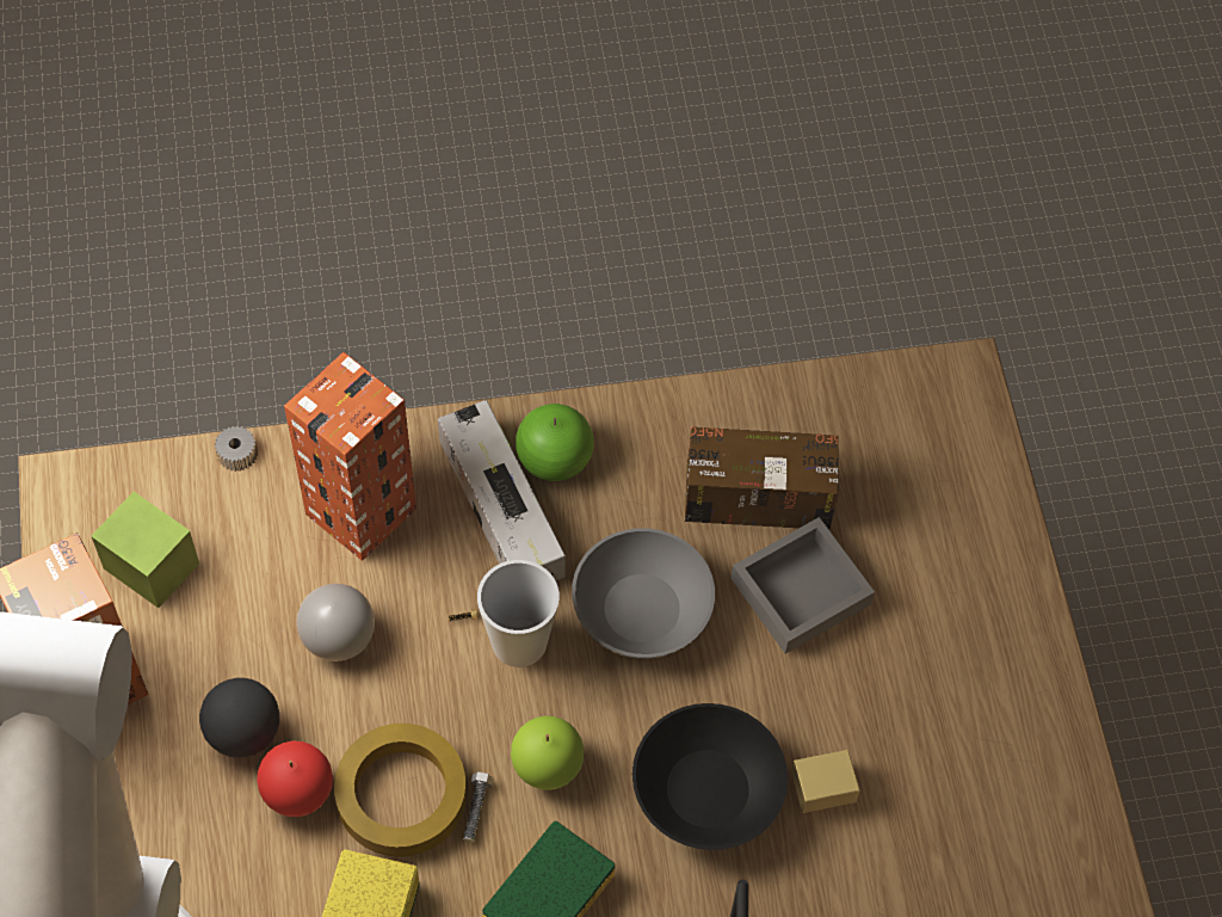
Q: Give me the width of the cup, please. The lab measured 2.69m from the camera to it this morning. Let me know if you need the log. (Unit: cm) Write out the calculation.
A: Depth ~ 269.0 cm (given)
Opposite edges: (481, 613), (554, 613)
Size in pixels = 554 - 481 = 73 px
Focal length ~ 2290 px
True size = depth * size in pixels / focal length = 269.0 * 73 / 2290 = 8.6 cm
